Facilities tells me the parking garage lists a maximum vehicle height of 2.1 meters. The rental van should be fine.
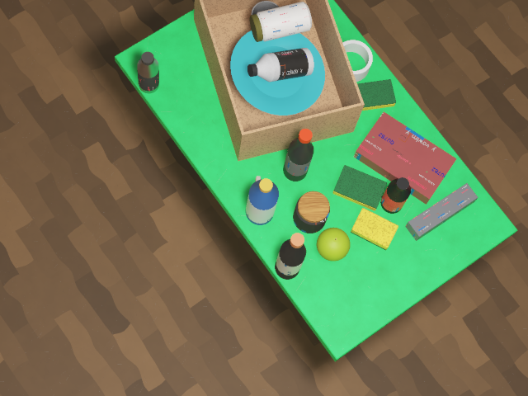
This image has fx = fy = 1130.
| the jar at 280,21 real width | 0.07 meters |
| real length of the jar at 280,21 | 0.15 meters |
